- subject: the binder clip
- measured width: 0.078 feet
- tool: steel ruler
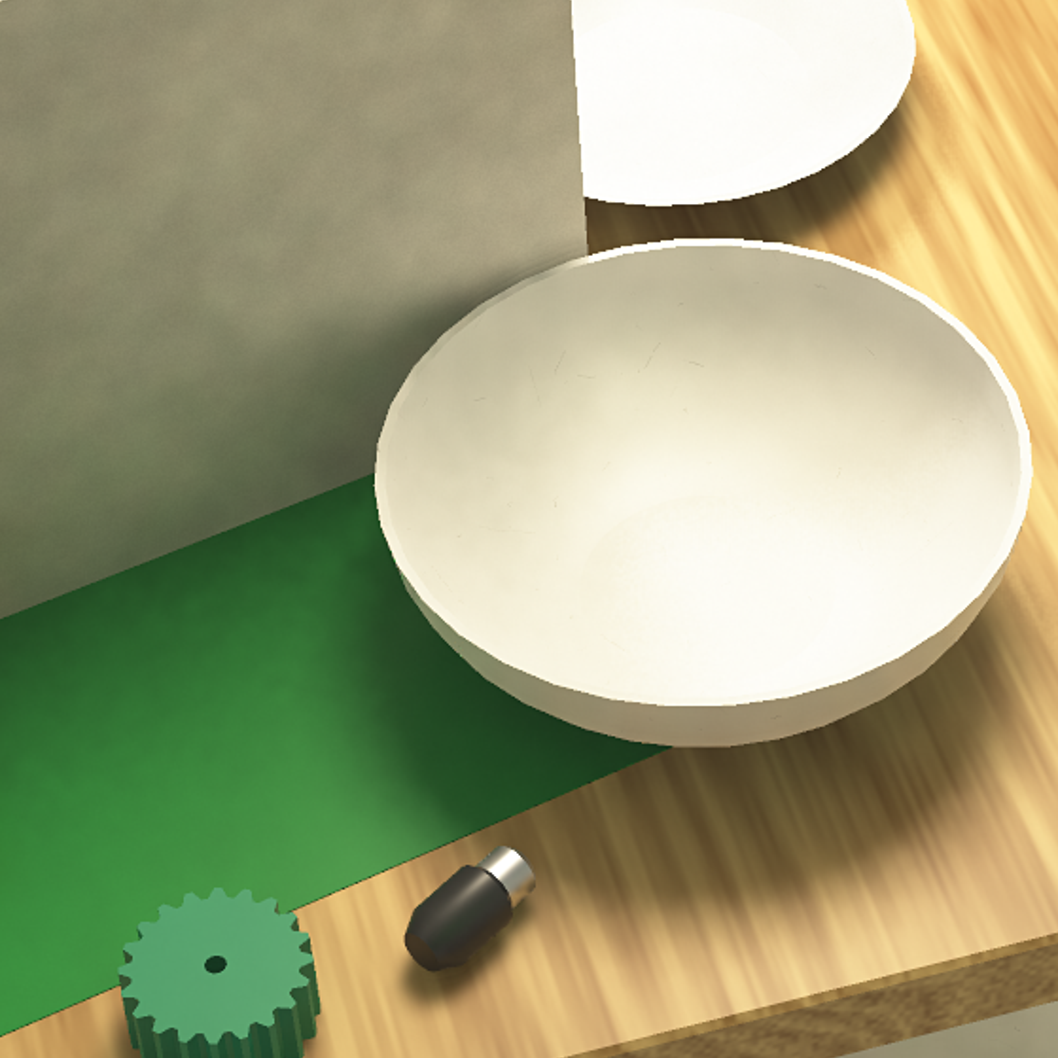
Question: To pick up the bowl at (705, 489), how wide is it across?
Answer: 0.6 feet

